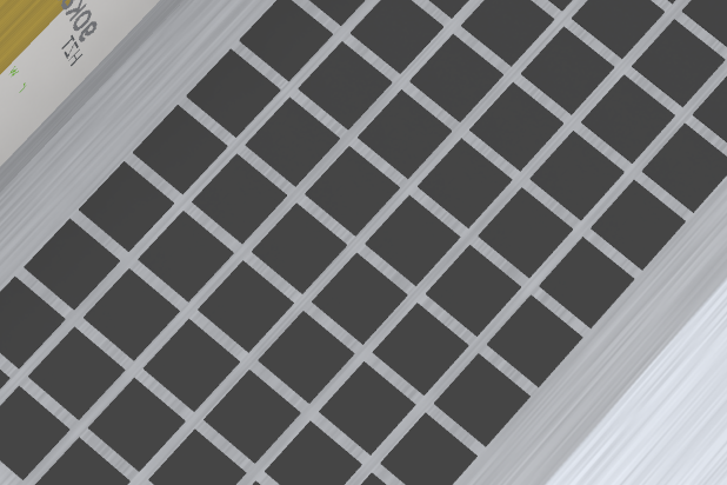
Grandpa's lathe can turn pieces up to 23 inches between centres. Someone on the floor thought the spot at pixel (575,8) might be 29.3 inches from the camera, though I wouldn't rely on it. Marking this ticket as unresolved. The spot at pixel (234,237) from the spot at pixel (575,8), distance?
4 inches
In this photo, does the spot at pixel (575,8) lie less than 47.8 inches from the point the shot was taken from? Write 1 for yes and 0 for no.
1
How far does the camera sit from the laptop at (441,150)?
34.6 inches
